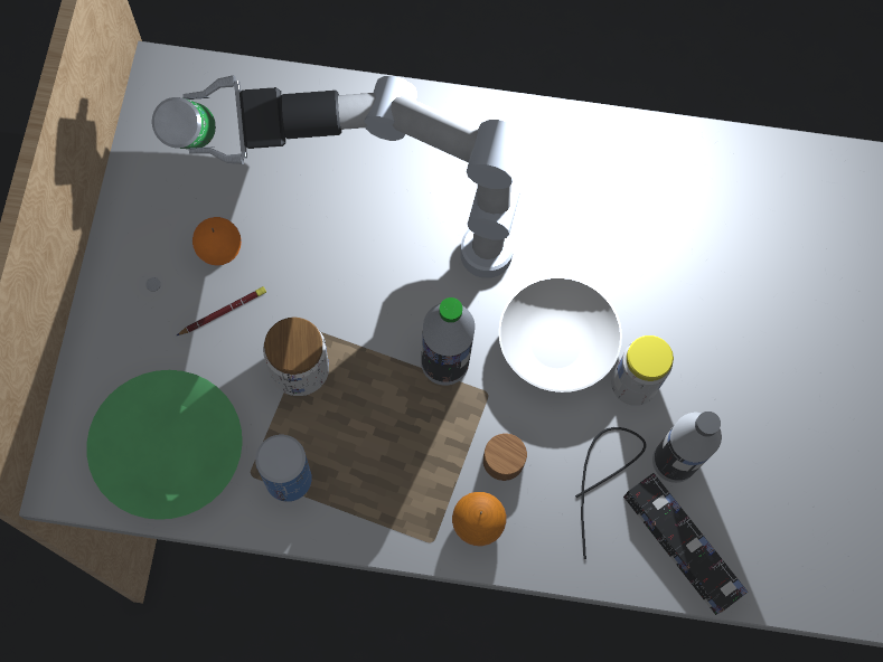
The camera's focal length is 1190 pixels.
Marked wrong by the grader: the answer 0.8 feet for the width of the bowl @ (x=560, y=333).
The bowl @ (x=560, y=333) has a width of 0.6 feet.
